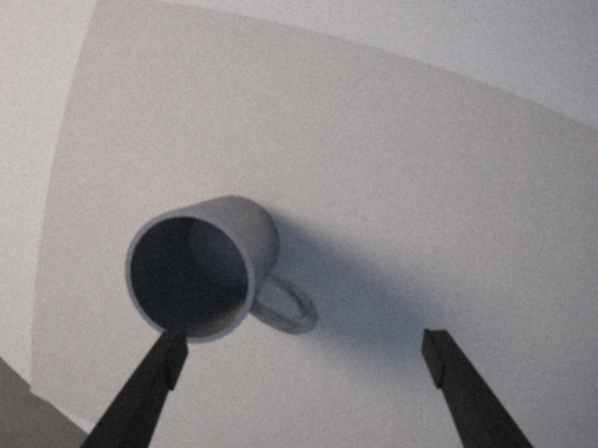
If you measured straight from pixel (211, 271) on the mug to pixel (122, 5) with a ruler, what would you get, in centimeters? 20.8cm
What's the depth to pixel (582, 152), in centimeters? 26.6cm
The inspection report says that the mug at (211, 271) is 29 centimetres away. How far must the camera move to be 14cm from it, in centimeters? 15cm
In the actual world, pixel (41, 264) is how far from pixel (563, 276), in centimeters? 40.1cm
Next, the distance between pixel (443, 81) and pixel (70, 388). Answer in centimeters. 37.9cm
